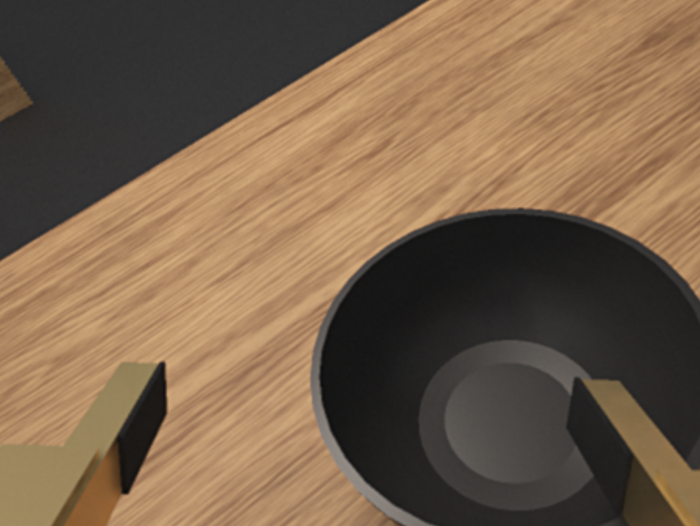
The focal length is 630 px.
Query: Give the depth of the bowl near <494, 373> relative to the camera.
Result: about 23.7 centimetres
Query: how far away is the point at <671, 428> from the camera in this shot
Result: about 18.8 centimetres
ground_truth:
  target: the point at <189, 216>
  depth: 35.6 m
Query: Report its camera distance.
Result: I think there's been a mix-up: it looks like 35.6 centimetres, not 35.6 m.
